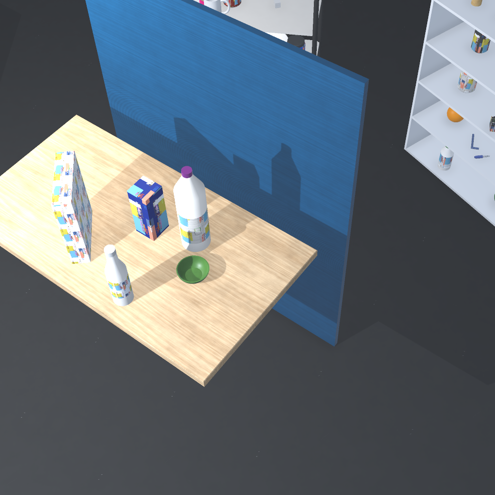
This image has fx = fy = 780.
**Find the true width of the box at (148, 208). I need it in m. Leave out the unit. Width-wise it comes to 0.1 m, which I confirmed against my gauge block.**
0.1

